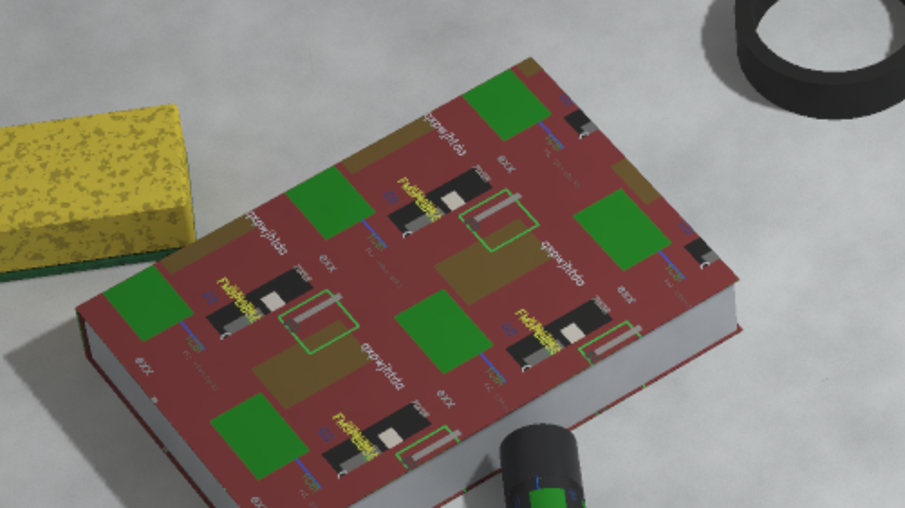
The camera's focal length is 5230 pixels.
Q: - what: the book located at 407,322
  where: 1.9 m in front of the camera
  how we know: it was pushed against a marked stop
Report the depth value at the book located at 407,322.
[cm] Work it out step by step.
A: Distance ≈ 190.0 cm (given)
Answer: 190.0 cm
